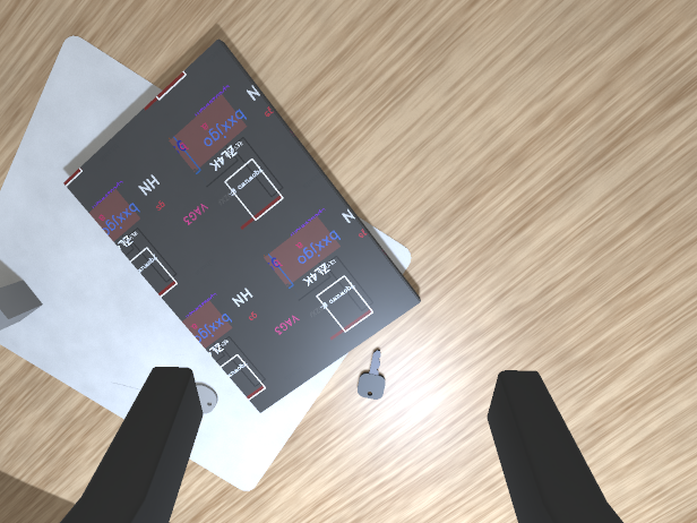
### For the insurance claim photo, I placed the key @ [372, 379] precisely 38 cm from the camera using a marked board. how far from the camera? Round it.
38 cm

